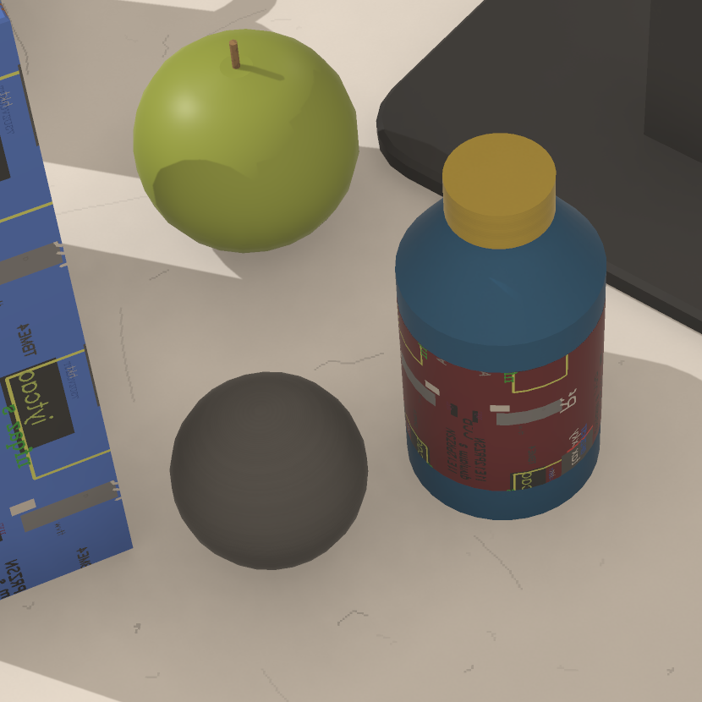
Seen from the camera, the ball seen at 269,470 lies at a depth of 25.7 inches.
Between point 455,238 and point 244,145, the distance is 4.4 inches.
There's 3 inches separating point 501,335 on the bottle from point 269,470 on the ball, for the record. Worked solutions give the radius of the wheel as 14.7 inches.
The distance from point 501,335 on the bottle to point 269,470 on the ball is 3 inches.
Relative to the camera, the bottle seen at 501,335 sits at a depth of 25.3 inches.
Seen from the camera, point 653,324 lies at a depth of 29.7 inches.
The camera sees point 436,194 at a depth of 31.2 inches.
